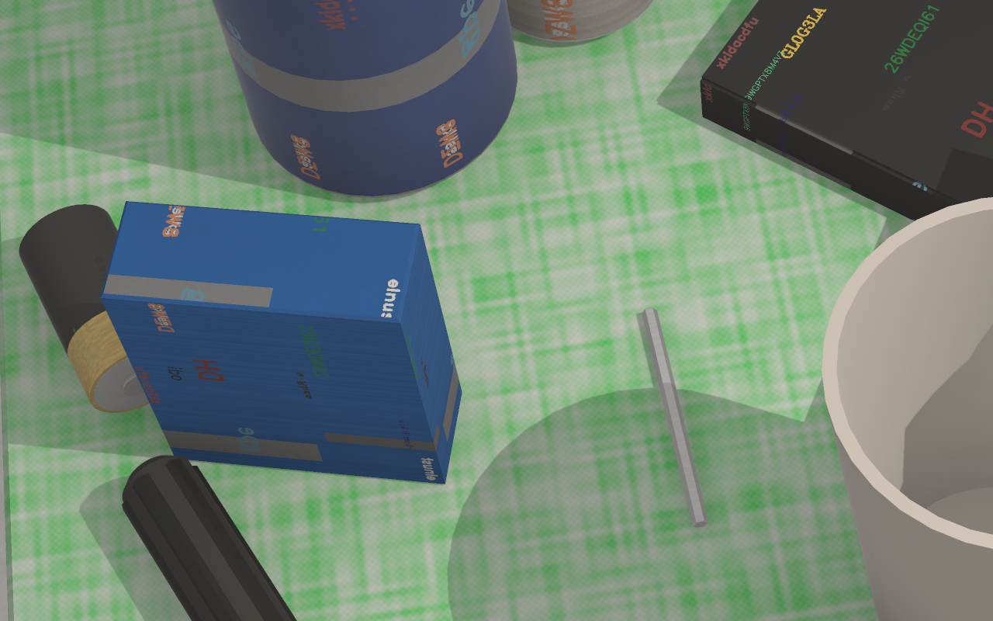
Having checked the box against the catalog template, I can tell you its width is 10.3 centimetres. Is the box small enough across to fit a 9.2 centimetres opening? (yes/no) No
